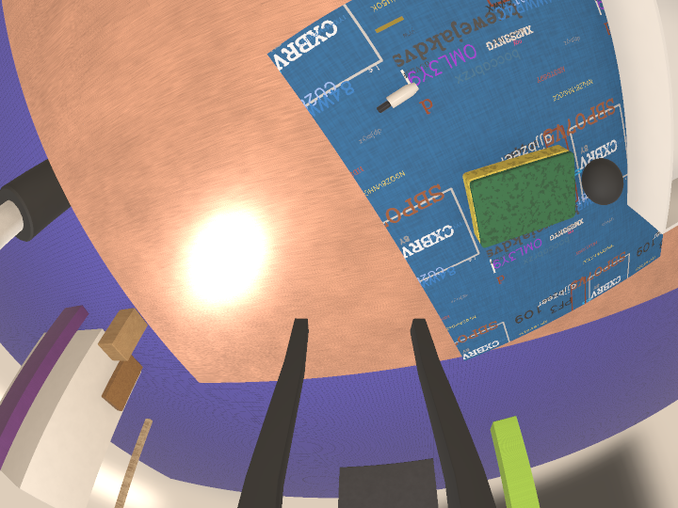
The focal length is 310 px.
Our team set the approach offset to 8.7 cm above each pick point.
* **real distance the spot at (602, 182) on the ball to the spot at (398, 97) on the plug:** 19.6 cm
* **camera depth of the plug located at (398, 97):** 20.9 cm
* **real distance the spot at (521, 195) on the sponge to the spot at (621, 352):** 232.7 cm
